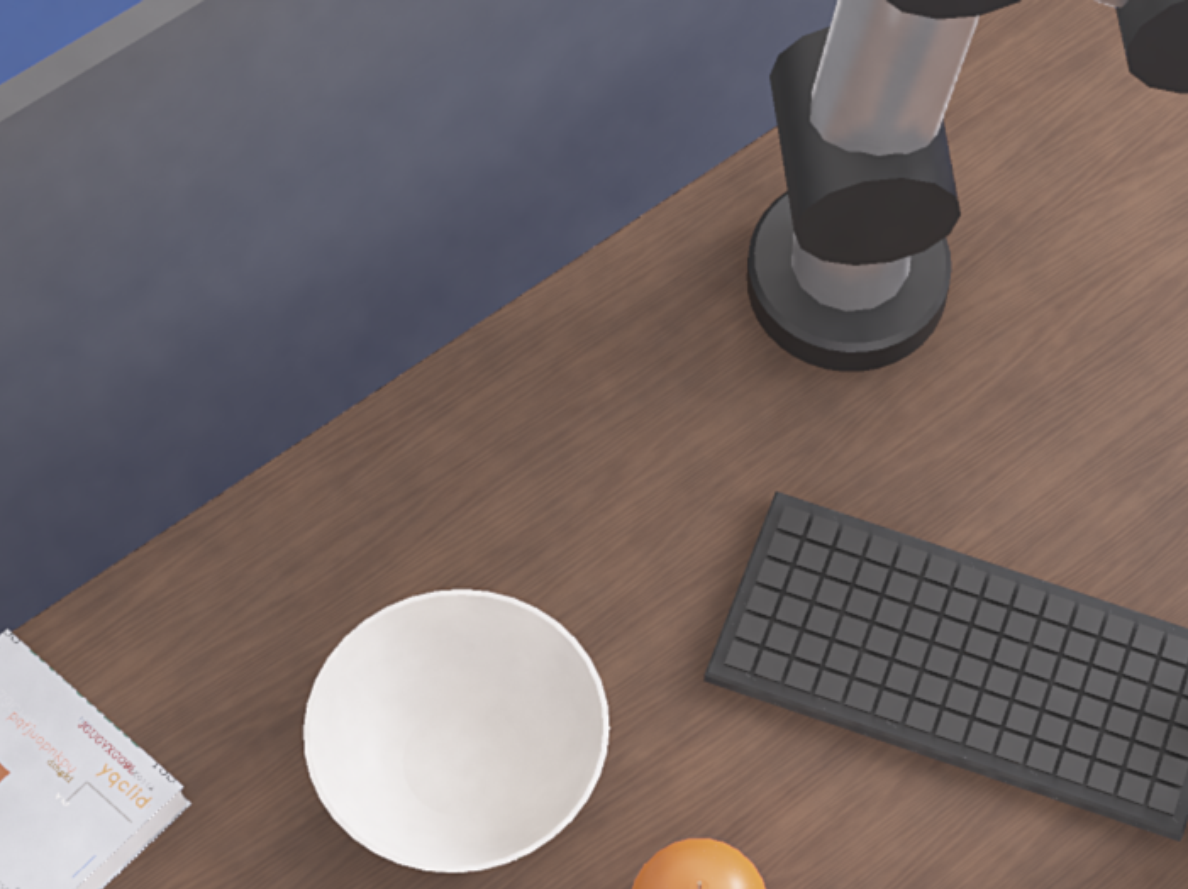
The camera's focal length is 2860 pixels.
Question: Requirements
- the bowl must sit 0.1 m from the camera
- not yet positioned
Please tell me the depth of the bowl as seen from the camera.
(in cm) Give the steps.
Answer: Real size ≈ 17.2 cm
Edges: (305, 730), (607, 730)
Size in pixels = 607 - 305 = 302 px
Depth = focal length * real size / size in pixels = 2860 * 17.2 / 302 = 162.9 cm
